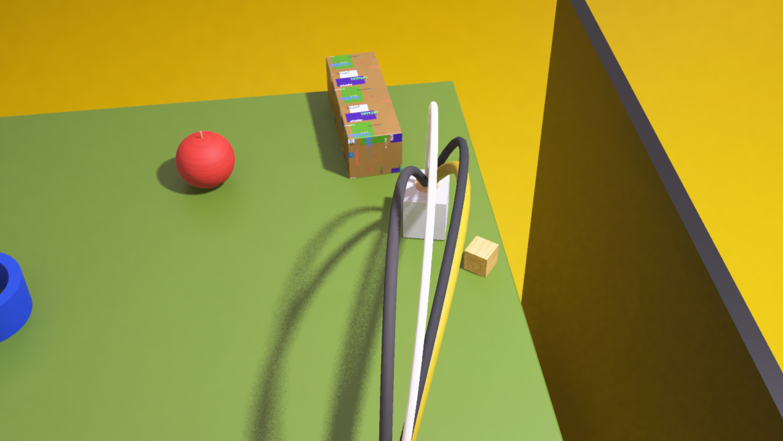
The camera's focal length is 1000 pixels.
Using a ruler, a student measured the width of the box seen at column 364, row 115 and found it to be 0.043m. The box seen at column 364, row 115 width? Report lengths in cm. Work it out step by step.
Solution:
Physical size = 4.3 cm (your figure)
No estimate is needed, so the answer is 4.3 cm.
